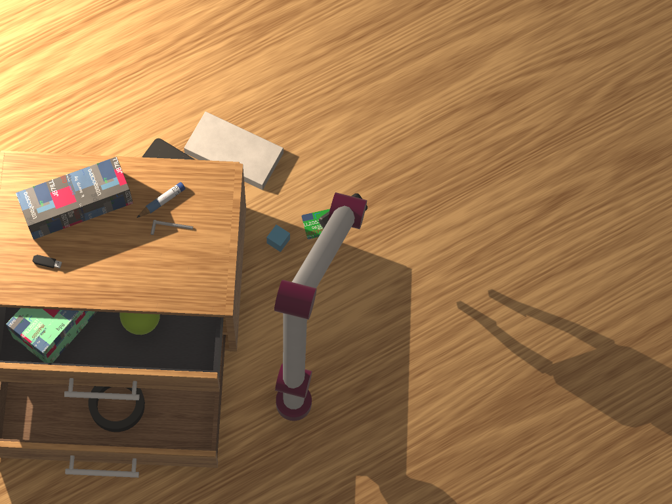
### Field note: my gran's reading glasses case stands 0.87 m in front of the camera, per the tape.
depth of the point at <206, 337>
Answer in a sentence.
The distance from the camera to the point at <206, 337> is 3.17 m.

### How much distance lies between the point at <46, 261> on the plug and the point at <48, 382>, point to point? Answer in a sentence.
The segment joining the point at <46, 261> on the plug and the point at <48, 382> has a length of 0.23 m.

